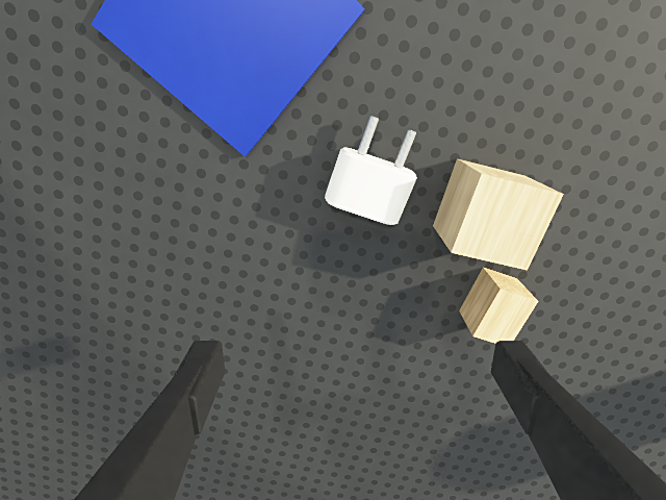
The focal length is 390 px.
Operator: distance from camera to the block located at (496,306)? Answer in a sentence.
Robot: It's roughly 20.2cm from the lens.
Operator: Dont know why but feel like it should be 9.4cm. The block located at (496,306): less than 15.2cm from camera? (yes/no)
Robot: no
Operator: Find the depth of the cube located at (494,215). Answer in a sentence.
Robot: The cube located at (494,215) sits about 17.1cm away.
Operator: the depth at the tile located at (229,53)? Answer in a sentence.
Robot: Its depth is about 17.8cm.
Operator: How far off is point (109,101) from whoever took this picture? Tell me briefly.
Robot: Approximately 19cm.
